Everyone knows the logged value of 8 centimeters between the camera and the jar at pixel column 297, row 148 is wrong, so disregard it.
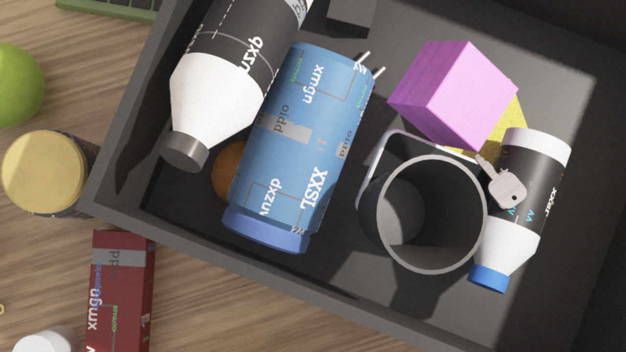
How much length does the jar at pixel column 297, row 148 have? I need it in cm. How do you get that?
Depth ≈ 56.6 cm
Edge pixels: (260, 243), (334, 52)
Span in the image = √((334 − 260)² + (243 − 52)²) = 205 px
Focal length ≈ 800 px
True span = depth × span in the image ÷ focal length = 56.6 × 205 ÷ 800 = 14.5 cm
